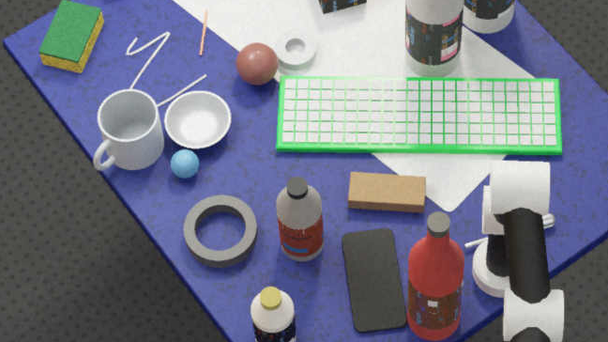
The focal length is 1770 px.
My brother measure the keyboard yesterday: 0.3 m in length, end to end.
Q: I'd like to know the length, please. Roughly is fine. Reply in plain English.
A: The longest visible dimension of the keyboard is 0.3 m.
